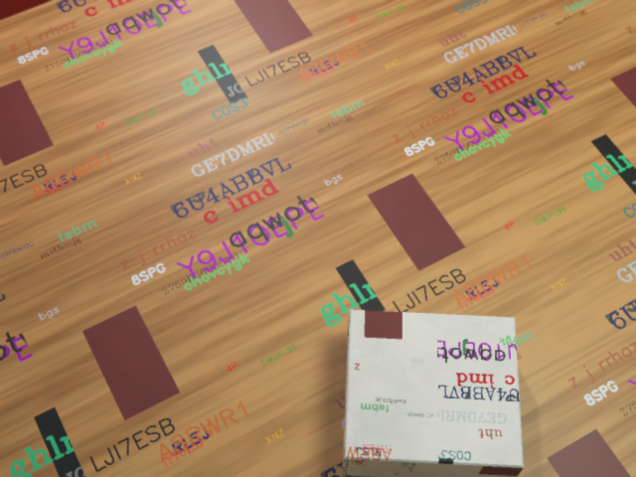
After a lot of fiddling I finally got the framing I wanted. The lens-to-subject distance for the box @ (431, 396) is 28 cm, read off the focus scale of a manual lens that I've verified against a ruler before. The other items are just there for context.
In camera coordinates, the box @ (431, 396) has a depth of 28 cm.
